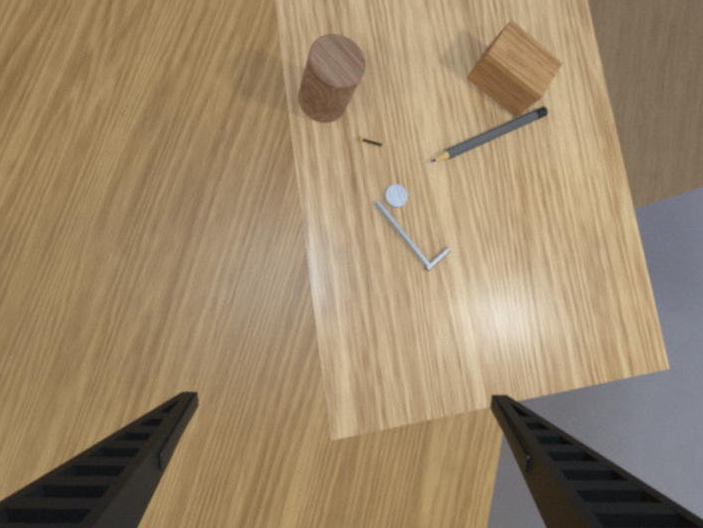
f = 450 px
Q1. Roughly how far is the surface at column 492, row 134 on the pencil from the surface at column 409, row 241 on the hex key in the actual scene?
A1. 128 mm

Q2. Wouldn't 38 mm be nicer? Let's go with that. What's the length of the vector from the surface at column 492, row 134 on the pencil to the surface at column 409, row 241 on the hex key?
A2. 128 mm

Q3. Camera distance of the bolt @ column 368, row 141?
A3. 376 mm

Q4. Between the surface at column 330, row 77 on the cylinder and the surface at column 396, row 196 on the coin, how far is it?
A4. 109 mm

